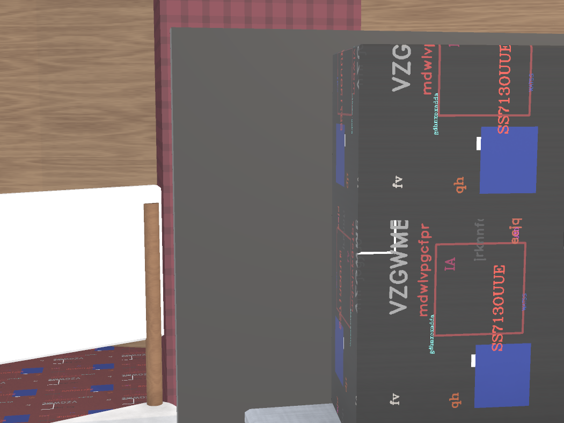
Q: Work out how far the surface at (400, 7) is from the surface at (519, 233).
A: About 306.9 cm, straight-line.
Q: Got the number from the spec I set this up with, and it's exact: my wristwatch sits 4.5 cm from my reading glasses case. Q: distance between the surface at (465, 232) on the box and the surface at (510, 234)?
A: approx 1.7 cm
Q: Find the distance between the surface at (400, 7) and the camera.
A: The surface at (400, 7) sits about 328.1 cm away.
